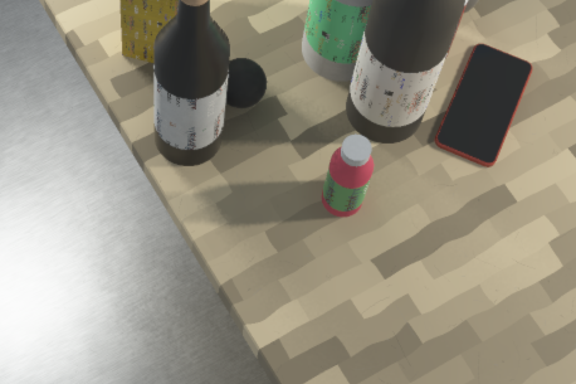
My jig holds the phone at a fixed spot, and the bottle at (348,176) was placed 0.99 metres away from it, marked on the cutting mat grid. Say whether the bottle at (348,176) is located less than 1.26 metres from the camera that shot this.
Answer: yes
